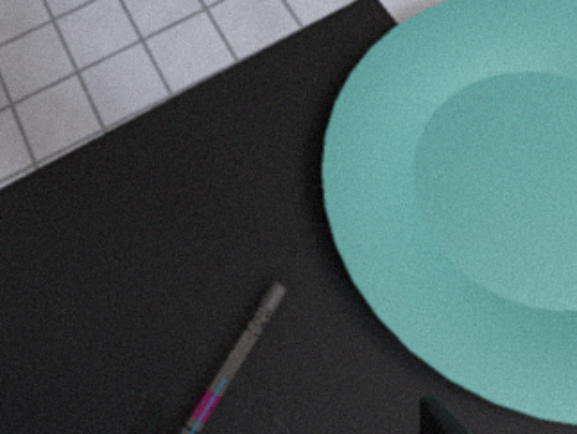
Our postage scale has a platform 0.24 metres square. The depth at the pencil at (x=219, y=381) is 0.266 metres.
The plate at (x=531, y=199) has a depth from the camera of 0.3 metres.
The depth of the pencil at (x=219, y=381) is 0.266 metres.
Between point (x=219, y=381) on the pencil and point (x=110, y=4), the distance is 0.293 metres.
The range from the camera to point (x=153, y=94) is 0.324 metres.
